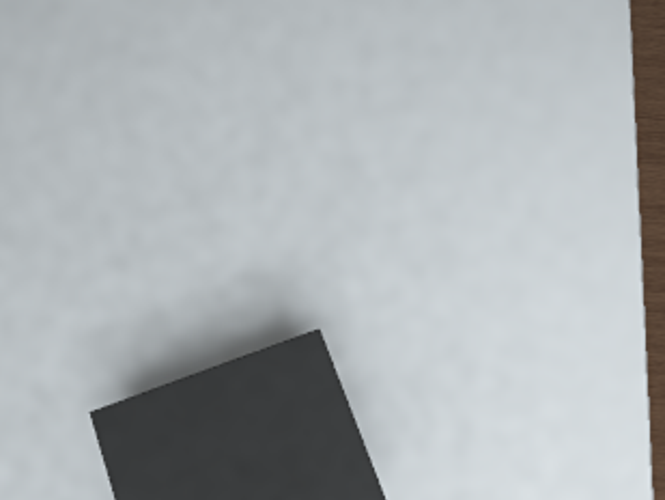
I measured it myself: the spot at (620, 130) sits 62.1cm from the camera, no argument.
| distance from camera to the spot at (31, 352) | 55.5cm |
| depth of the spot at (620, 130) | 62.1cm |
